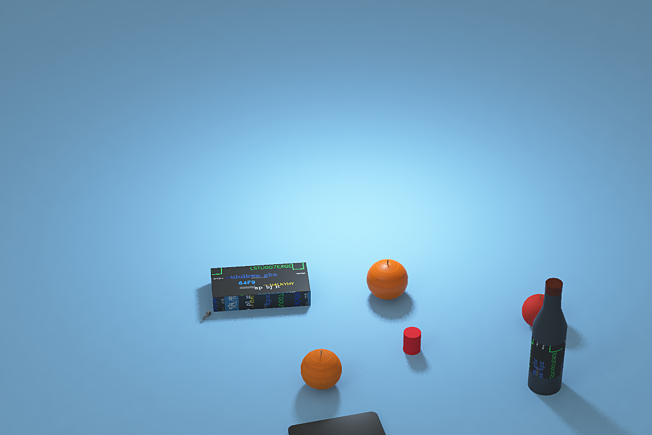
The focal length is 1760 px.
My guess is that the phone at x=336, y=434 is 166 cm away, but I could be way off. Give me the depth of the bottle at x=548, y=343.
The depth is 307 cm.
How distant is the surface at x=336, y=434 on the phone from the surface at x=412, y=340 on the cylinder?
They're about 26 cm apart.
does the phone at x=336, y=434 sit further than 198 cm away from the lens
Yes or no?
yes
